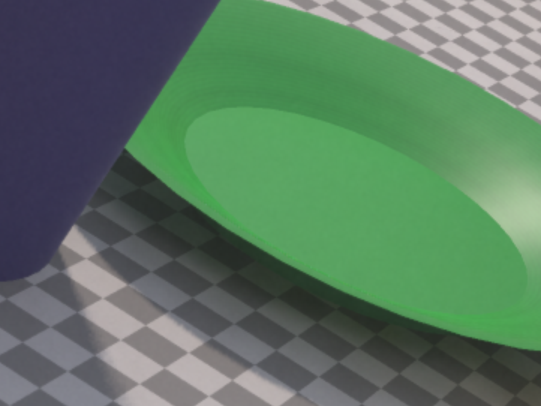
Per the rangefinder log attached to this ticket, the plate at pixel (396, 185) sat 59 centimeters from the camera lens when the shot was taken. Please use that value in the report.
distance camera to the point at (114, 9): 43 centimeters
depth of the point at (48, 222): 47 centimeters
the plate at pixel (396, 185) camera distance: 59 centimeters
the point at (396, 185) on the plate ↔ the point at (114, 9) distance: 17 centimeters
